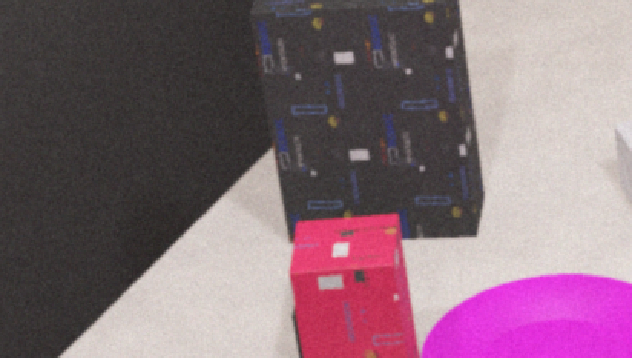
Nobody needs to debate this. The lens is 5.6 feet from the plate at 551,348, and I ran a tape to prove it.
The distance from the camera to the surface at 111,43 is 6.9 feet.
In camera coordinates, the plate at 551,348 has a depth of 5.6 feet.
